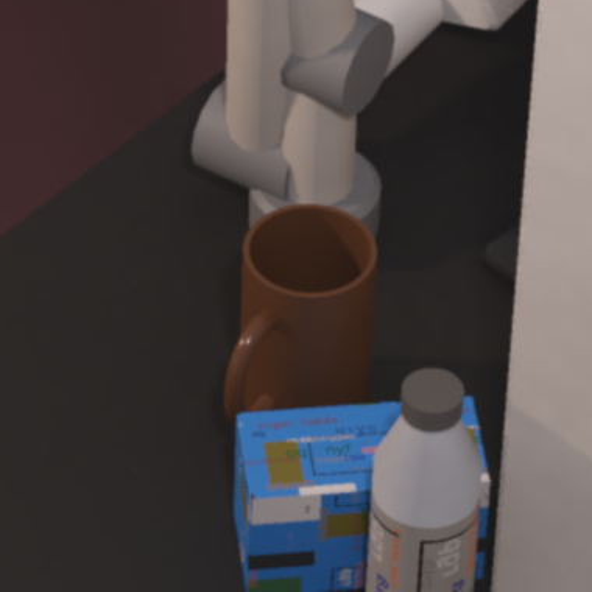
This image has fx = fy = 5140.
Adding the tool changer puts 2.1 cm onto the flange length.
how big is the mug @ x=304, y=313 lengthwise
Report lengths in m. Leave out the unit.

0.1

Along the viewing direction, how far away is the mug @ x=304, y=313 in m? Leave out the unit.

2.6

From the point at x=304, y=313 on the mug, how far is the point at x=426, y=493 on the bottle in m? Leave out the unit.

0.16

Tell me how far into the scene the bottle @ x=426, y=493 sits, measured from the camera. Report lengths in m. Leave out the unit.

2.48

